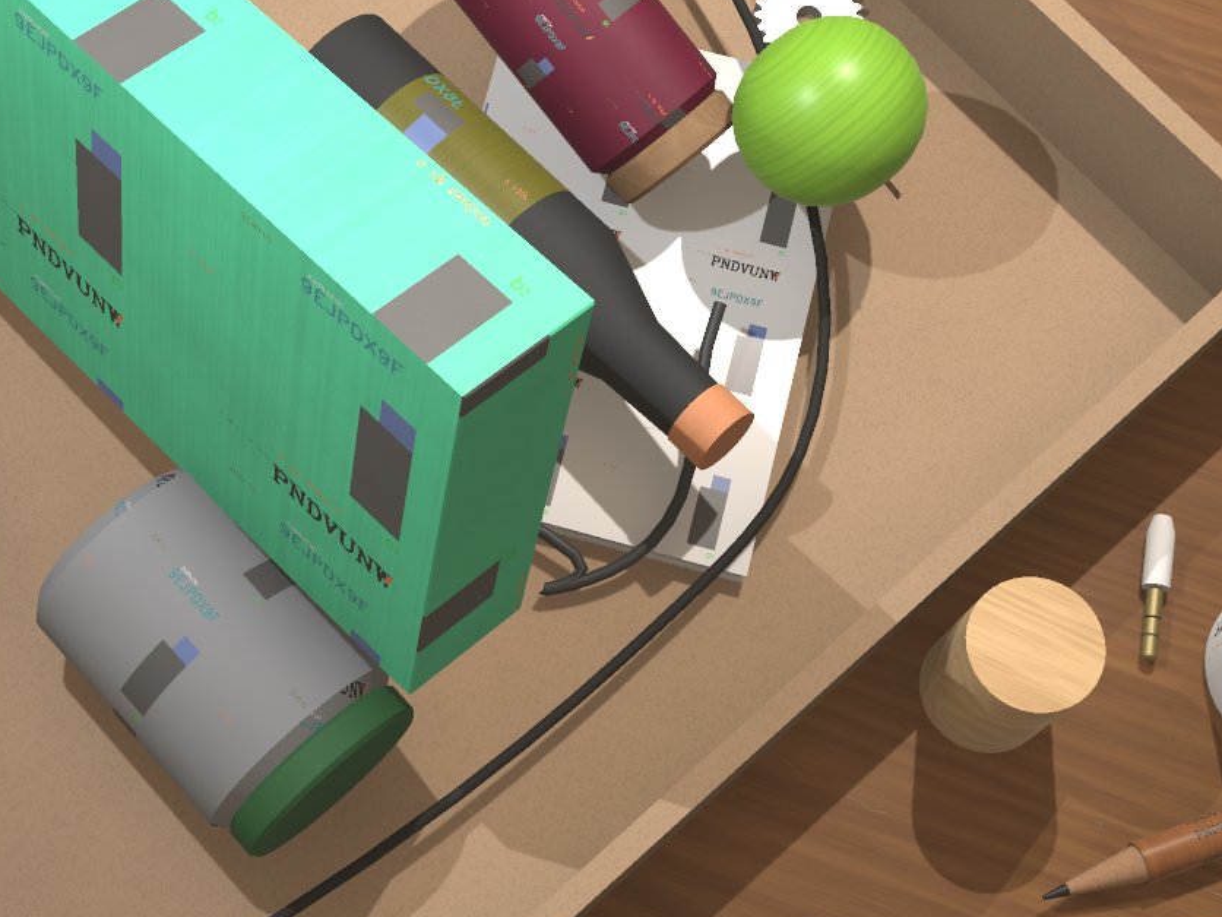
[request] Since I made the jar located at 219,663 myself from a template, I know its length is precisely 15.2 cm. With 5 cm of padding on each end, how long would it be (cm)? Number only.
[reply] 25.2
